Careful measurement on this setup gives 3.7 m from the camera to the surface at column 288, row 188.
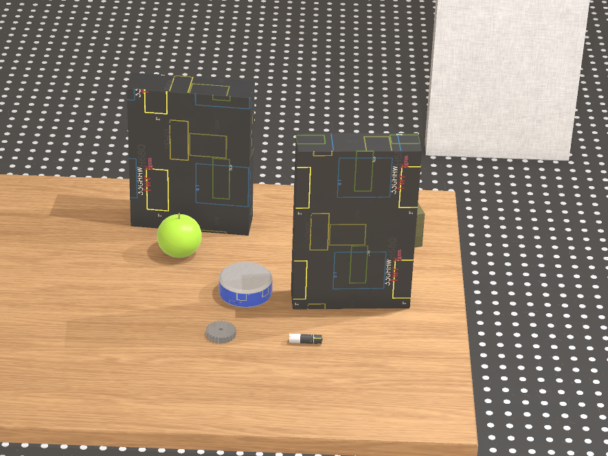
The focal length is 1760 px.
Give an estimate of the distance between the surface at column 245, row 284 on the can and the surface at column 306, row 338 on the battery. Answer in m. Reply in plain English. Straight-line distance, the surface at column 245, row 284 on the can to the surface at column 306, row 338 on the battery: 0.17 m.
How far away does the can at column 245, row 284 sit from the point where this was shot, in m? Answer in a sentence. Relative to the camera, the can at column 245, row 284 sits at a depth of 3.33 m.
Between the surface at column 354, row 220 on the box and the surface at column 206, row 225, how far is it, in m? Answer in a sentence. Measured point to point, the surface at column 354, row 220 on the box and the surface at column 206, row 225 are 0.42 m apart.
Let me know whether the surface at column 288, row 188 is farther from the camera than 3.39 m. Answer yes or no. yes
